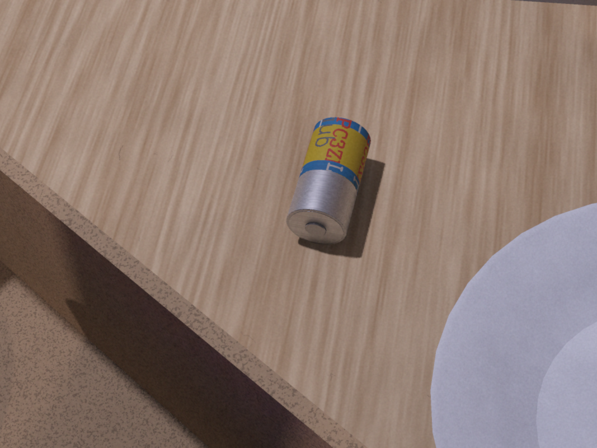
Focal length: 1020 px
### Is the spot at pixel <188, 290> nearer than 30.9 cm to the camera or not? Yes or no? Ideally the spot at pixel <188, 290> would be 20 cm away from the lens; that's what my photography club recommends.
no

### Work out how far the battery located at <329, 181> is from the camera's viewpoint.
42.3 cm

